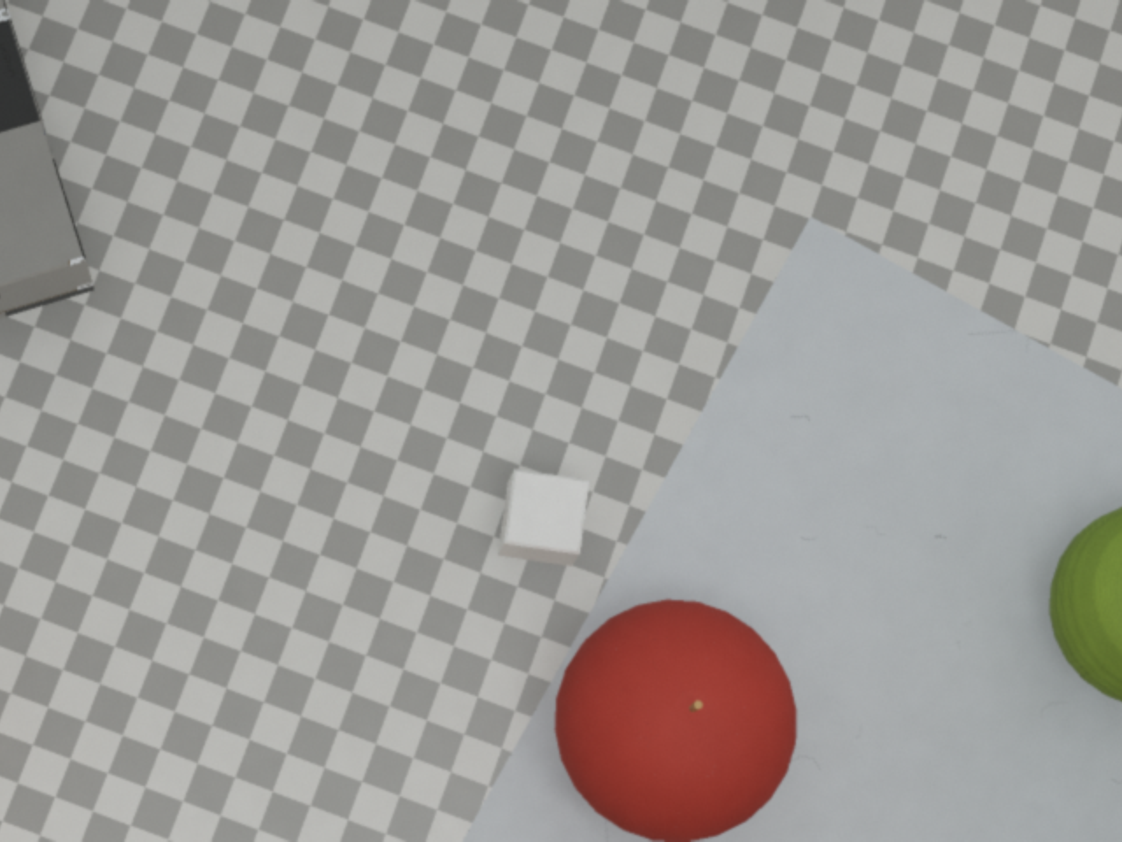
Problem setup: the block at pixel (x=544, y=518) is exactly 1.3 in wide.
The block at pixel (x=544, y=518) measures 1.3 in across.
